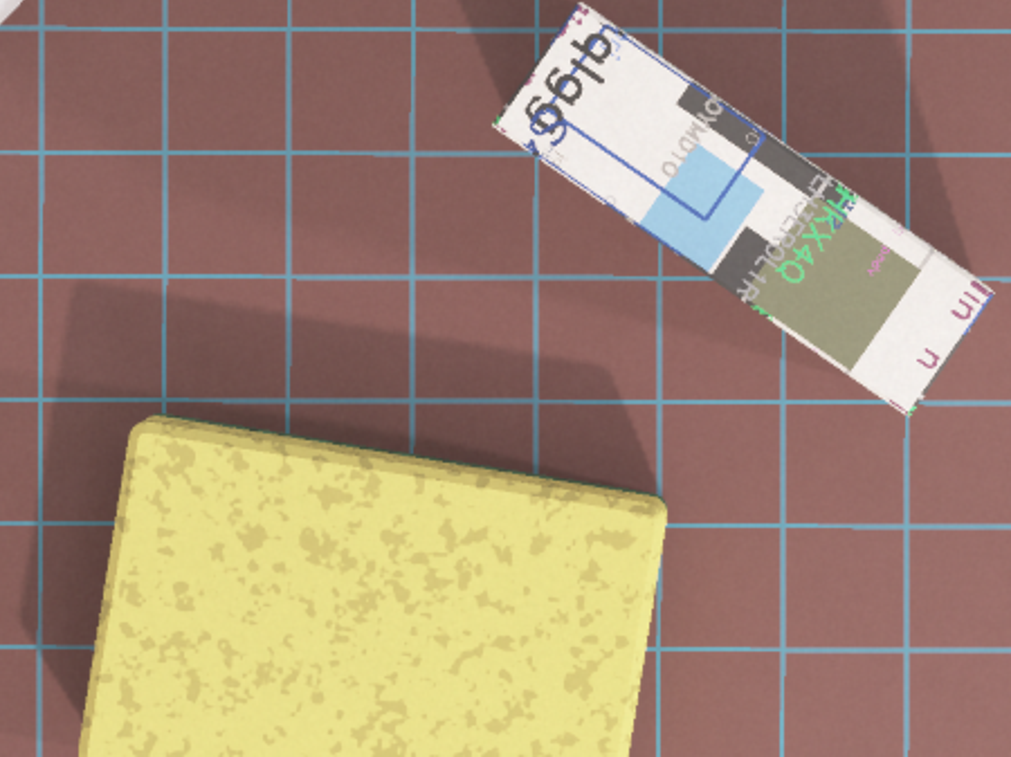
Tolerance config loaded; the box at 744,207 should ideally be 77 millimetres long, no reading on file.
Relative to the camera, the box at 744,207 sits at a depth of 840 millimetres.
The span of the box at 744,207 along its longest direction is 91 millimetres.
